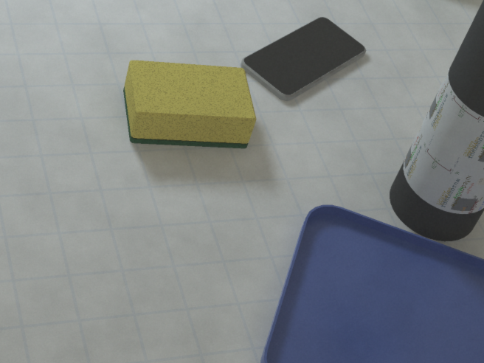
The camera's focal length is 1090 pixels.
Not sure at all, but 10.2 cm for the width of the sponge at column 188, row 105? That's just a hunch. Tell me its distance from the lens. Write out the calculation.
Real span: about 8.0 cm
Endpoints: (187, 145), (191, 64)
Span in the image = sqrt((191 - 187)^2 + (145 - 64)^2) = 81 px
Depth = focal length * real span / span in the image = 1090 * 8.0 / 81 = 107.7 cm
